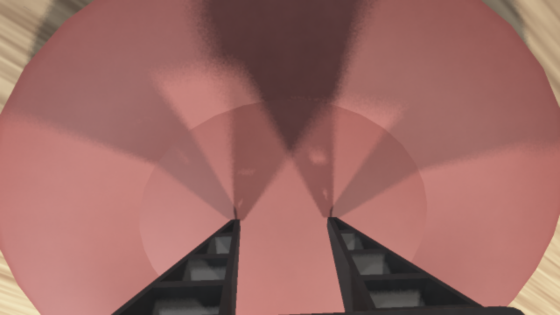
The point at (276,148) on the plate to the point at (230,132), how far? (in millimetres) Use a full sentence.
Measured point to point, the point at (276,148) on the plate and the point at (230,132) are 21 millimetres apart.
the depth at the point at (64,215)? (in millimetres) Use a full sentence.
The depth of the point at (64,215) is 143 millimetres.
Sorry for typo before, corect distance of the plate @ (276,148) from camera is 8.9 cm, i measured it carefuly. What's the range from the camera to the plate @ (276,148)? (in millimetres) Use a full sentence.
The plate @ (276,148) is at a depth of 89 millimetres.
